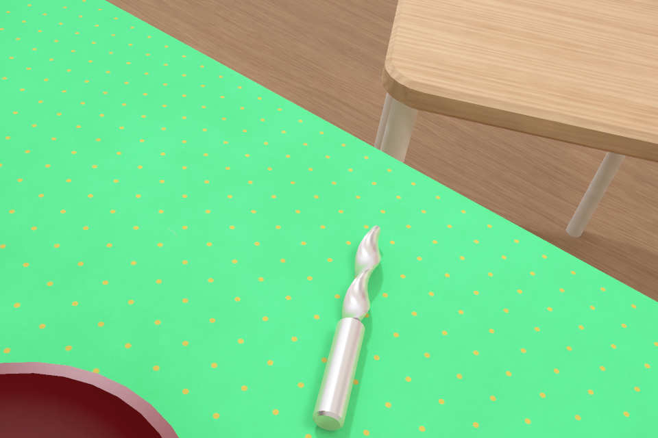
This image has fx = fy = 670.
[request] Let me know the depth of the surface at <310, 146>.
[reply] I'd say 0.266m.
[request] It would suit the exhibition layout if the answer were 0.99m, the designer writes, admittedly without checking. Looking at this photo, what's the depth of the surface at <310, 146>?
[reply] It's about 0.266m away.
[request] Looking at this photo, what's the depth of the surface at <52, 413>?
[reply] The surface at <52, 413> sits about 0.156m away.
